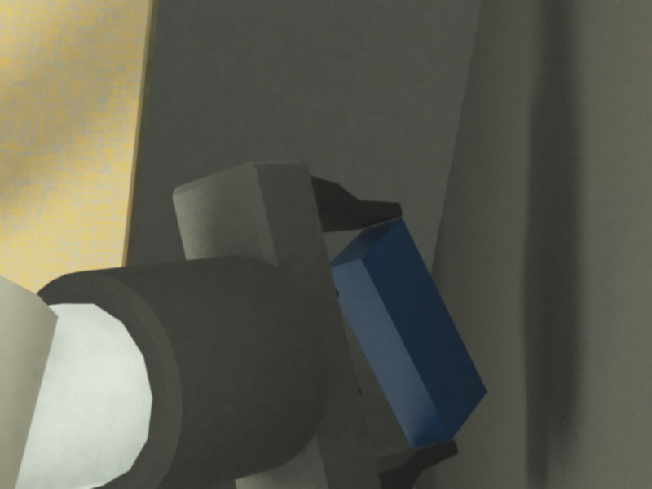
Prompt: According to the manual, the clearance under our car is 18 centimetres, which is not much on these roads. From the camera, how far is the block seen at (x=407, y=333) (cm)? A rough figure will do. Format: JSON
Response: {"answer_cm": 60}

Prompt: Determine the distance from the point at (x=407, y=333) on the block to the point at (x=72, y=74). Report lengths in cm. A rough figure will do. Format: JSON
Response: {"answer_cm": 42}

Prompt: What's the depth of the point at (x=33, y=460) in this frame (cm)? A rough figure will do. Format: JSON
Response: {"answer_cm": 43}

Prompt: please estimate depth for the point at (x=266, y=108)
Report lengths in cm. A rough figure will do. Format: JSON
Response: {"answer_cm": 166}

